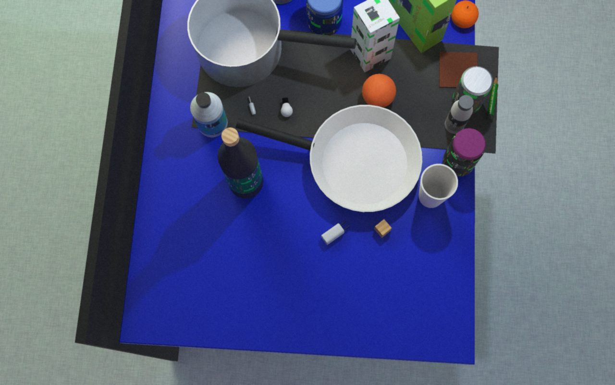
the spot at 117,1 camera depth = 267 centimetres
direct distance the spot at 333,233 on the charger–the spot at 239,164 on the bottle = 28 centimetres
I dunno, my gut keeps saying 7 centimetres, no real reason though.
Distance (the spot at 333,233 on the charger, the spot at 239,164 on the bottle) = 28 centimetres
